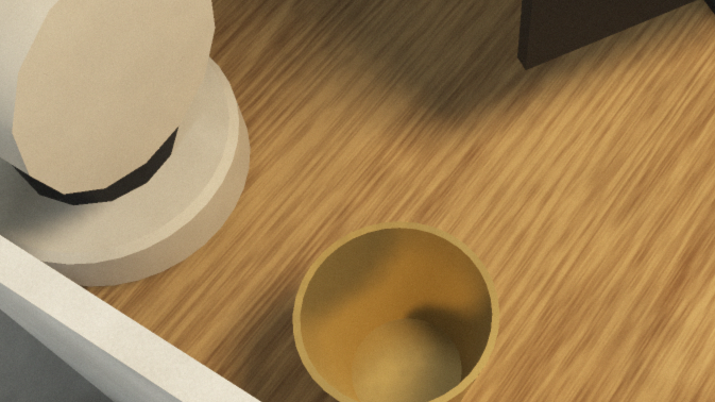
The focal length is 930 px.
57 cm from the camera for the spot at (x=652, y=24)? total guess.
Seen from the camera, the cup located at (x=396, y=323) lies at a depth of 45 cm.
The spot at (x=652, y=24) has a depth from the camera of 53 cm.
